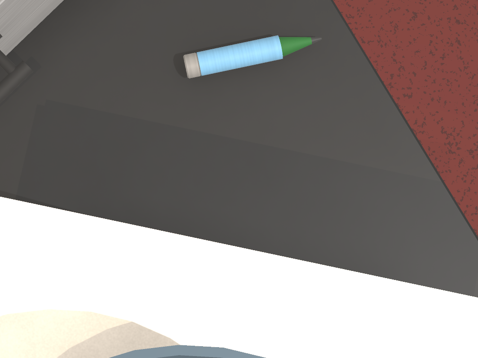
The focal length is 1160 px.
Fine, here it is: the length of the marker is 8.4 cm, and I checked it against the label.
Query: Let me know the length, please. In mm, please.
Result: 84 millimetres
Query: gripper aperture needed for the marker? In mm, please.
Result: 14 millimetres
